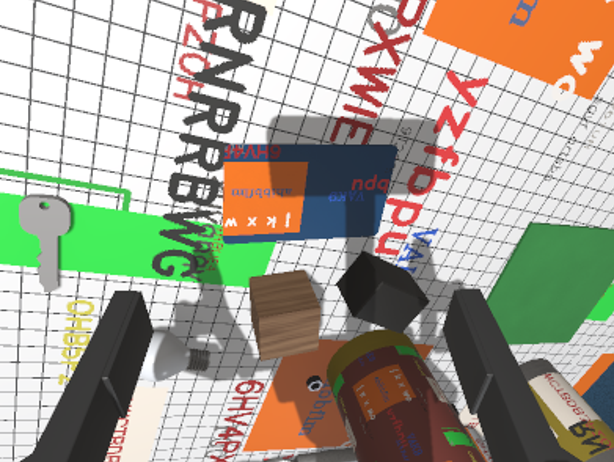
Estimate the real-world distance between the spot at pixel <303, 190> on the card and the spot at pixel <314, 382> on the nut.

14.6 cm

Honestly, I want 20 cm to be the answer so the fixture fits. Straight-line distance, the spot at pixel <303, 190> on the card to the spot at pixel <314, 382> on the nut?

14.6 cm

